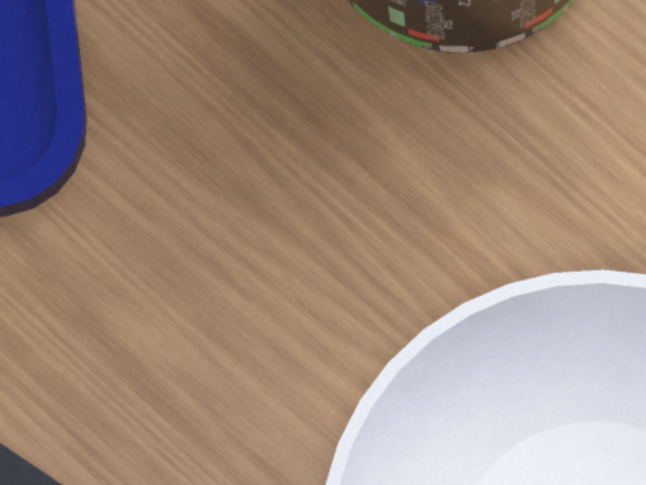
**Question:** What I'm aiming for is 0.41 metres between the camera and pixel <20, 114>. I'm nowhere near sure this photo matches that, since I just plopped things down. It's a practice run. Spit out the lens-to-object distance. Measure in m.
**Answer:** 1.5 metres.

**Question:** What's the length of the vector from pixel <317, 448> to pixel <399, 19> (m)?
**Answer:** 0.1 metres.

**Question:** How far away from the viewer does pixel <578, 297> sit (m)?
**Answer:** 1.45 metres.

